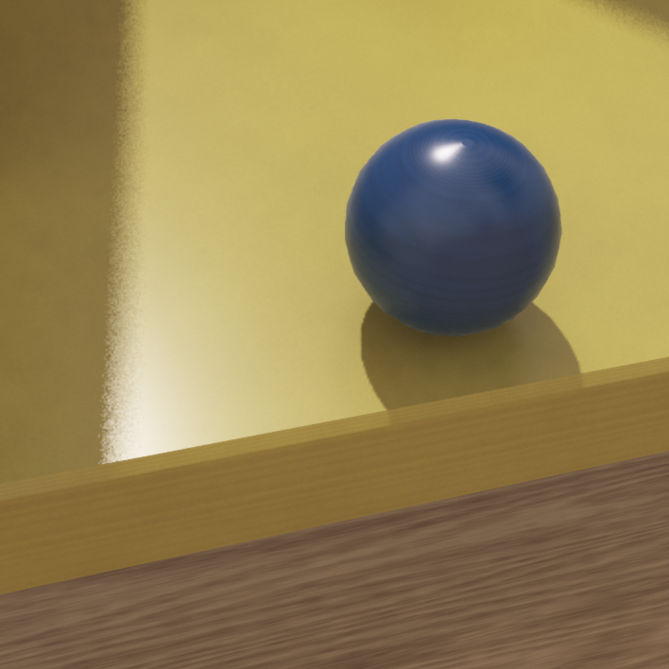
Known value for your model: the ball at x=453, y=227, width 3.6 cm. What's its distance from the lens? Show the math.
True size = 3.6 cm (your figure)
Opposite edges: (345, 227), (560, 227)
Size in pixels = 560 - 345 = 215 px
Focal length ~ 1430 px
Depth = focal length * true size / size in pixels = 1430 * 3.6 / 215 = 23.9 cm
